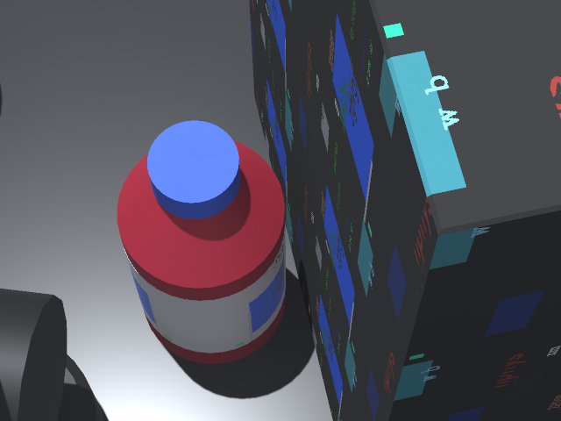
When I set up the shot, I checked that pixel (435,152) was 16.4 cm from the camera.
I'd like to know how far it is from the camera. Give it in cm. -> 16.4 cm.
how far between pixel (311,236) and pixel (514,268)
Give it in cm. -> About 14 cm.
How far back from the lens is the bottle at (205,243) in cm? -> About 30.4 cm.
